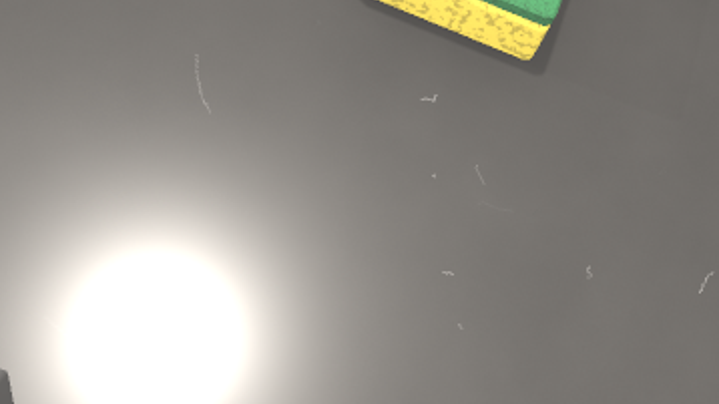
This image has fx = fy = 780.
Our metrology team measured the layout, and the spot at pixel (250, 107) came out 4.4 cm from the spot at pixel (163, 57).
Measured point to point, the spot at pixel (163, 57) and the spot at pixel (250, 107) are 4.4 cm apart.
